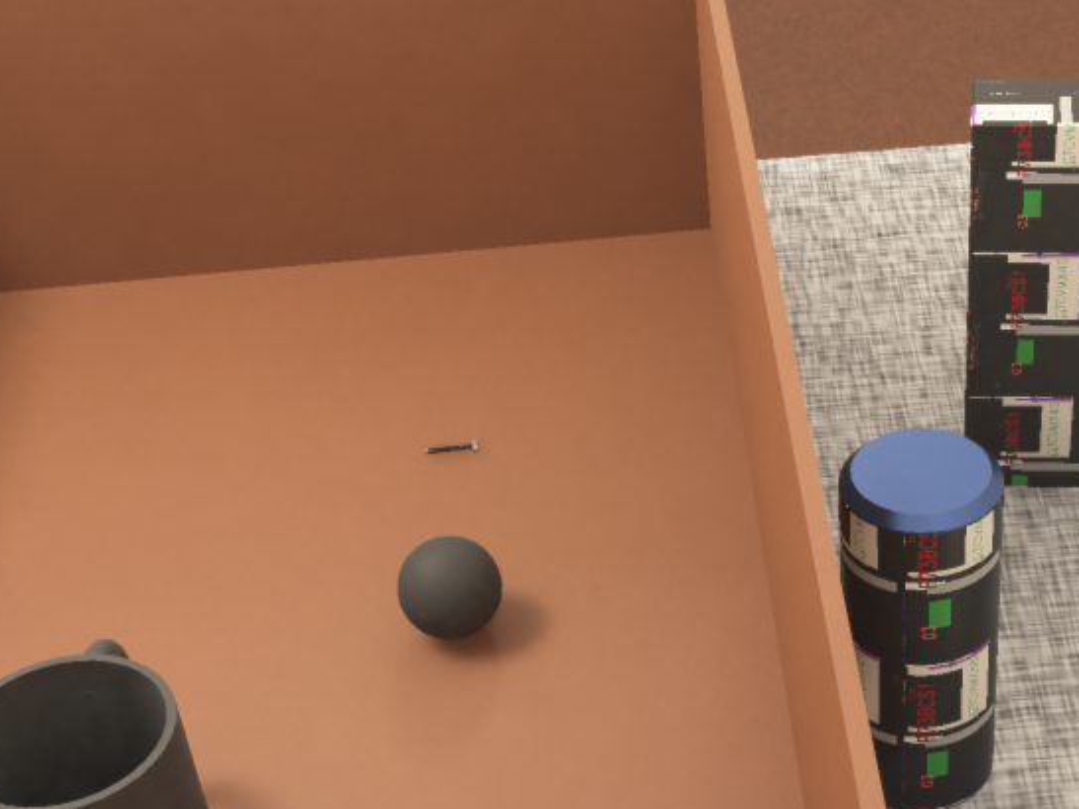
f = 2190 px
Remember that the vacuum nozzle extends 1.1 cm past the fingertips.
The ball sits 81.7 cm from the camera.
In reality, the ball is 3.9 cm wide.
